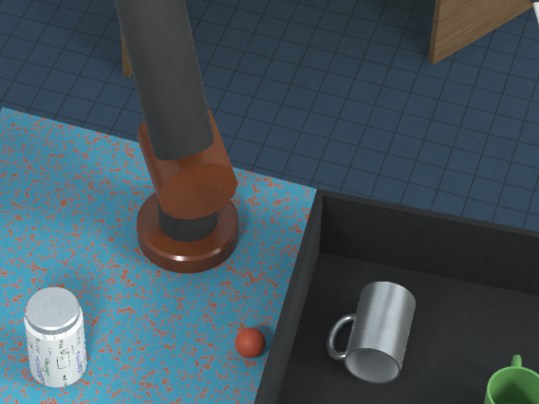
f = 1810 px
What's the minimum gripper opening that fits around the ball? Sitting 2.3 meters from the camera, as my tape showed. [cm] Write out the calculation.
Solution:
Distance = 230.0 cm (as stated)
Endpoints: (239, 353), (260, 331)
Size in pixels = √((260 - 239)² + (353 - 331)²) = 30 px
True size = distance · size in pixels / focal length = 230.0 · 30 / 1810 = 3.8 cm
